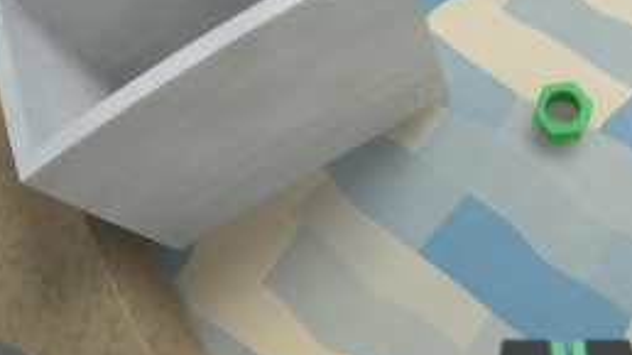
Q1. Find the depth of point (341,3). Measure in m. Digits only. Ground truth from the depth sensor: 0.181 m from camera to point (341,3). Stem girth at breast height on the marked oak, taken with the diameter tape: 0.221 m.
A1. 0.181

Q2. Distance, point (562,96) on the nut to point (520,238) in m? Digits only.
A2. 0.052

